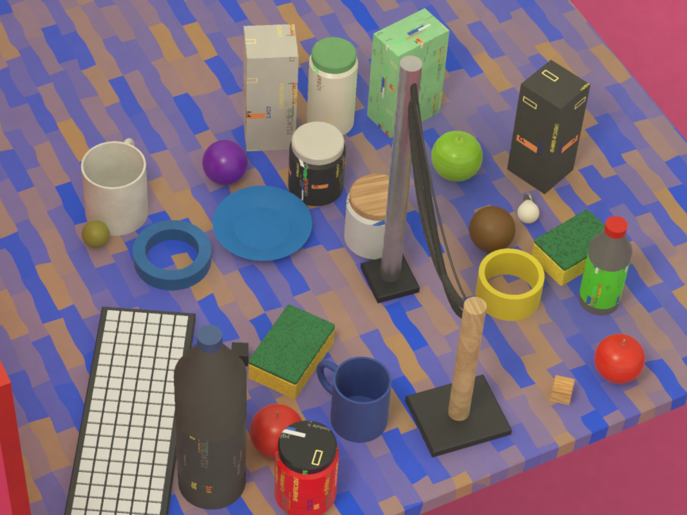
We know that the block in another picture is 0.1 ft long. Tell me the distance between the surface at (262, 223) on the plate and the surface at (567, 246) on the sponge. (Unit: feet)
~1.4 ft
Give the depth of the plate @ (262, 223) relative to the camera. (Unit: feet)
~9 ft
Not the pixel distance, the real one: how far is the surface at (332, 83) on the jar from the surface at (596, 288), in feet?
~1.6 ft
